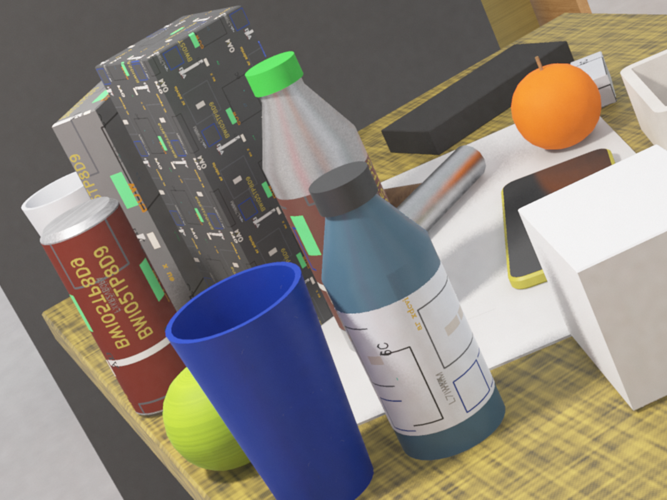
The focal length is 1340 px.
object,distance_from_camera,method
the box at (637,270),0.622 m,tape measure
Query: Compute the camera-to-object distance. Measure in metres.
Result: It's 0.622 m away.
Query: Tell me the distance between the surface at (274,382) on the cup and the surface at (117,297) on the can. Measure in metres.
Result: It comes to 0.231 m.
